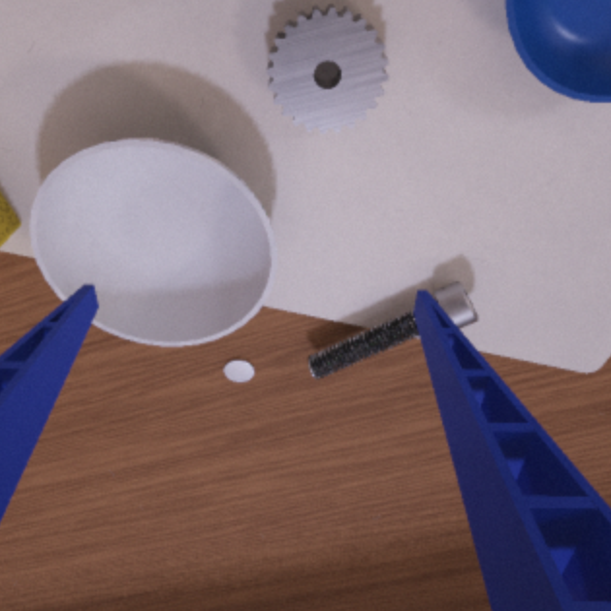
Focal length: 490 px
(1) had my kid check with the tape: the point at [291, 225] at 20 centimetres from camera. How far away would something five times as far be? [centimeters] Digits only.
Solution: 100
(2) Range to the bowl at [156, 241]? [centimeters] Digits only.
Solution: 20.1
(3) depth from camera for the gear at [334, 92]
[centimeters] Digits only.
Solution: 15.4
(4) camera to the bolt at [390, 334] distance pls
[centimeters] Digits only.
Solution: 22
